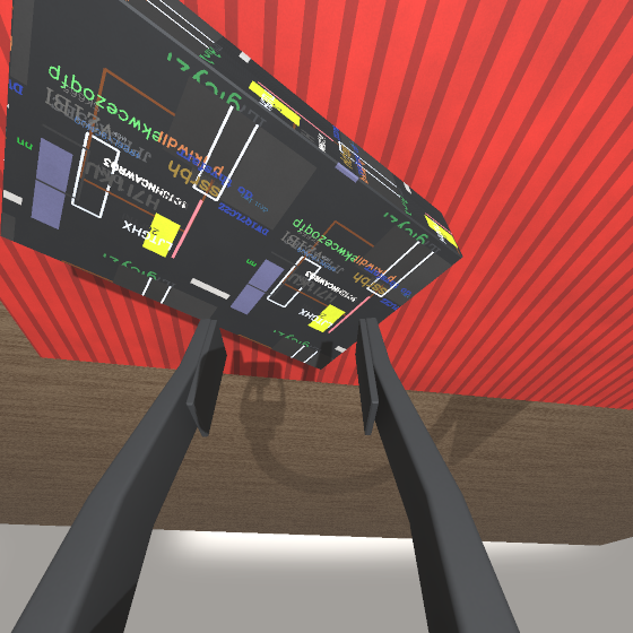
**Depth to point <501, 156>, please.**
7.5 inches

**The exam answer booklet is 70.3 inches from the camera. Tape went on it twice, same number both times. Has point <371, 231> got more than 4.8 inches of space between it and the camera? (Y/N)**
Y

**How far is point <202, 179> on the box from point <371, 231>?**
3.2 inches

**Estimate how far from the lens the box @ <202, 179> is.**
6 inches

